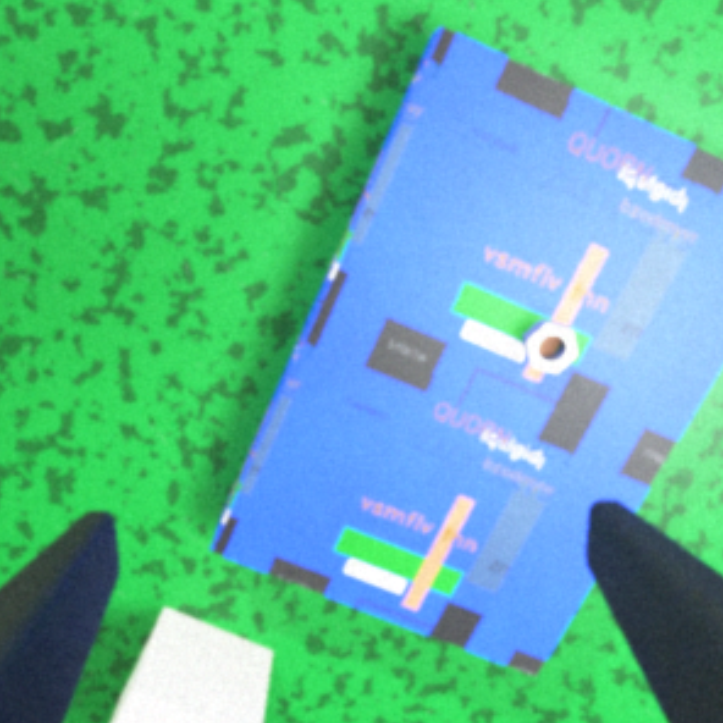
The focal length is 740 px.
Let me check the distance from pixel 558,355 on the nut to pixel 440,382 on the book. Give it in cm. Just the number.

4.3

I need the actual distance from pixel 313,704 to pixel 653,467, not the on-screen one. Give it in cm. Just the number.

19

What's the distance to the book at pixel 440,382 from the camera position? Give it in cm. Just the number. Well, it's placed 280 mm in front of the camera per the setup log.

28

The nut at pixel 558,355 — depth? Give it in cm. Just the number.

27.4

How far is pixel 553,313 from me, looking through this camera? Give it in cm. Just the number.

27.3

